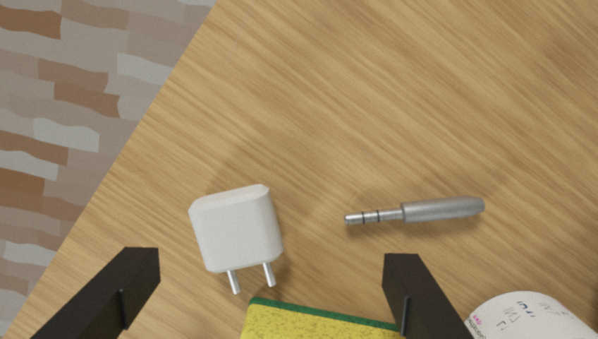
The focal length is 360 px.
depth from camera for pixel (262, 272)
19.7 cm
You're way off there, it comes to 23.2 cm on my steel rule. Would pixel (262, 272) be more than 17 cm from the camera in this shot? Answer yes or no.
Yes
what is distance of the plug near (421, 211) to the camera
20.9 cm
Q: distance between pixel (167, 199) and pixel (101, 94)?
7.1 cm
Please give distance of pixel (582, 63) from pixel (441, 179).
10 cm
